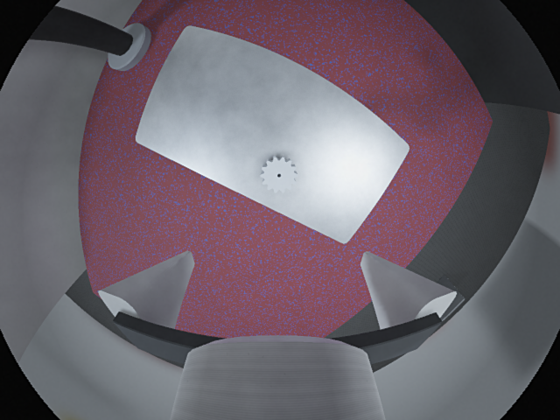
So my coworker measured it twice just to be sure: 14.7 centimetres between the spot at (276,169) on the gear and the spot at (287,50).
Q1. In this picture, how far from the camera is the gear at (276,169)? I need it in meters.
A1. 0.209 m.

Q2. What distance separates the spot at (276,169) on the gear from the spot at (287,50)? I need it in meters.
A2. 0.147 m.

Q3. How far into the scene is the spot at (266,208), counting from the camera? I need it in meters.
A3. 0.246 m.

